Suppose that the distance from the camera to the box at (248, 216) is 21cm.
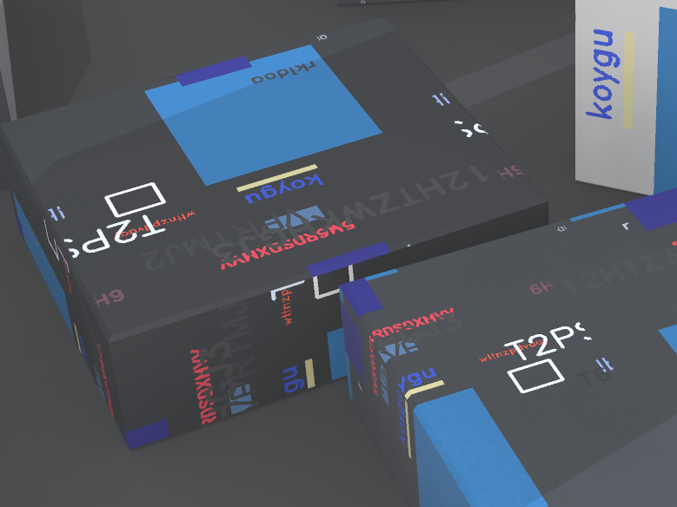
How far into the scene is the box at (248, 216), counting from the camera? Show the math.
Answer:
Distance = 21.0 cm (your figure)
So the depth is 21.0 cm.
